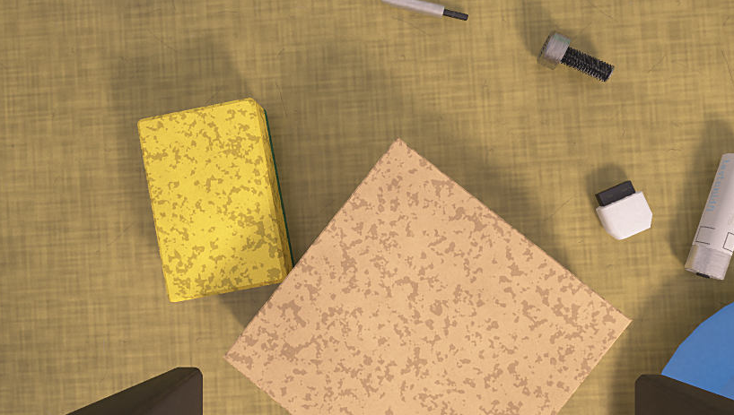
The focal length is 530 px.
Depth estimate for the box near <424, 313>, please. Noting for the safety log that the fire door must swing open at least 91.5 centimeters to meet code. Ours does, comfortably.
24.8 centimeters.

